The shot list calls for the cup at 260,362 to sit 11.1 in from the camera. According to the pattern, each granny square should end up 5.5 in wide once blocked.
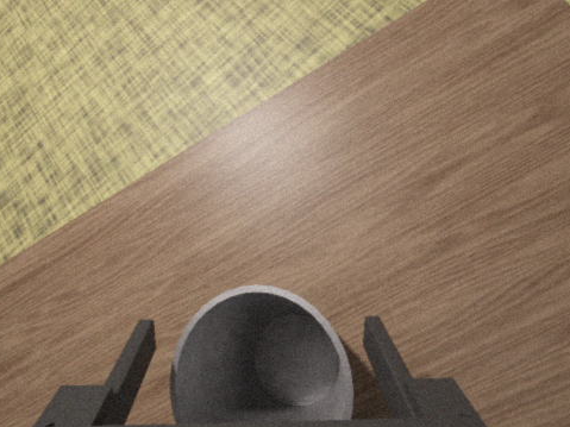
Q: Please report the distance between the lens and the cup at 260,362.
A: 9.4 in
